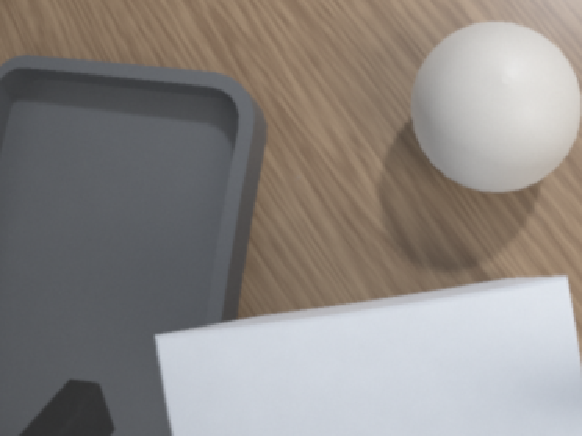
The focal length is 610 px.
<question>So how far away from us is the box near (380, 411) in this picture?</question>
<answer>About 11.8 cm.</answer>
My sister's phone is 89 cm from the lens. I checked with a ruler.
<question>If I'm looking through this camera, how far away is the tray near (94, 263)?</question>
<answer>About 23.3 cm.</answer>
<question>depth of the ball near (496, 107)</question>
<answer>About 15.7 cm.</answer>
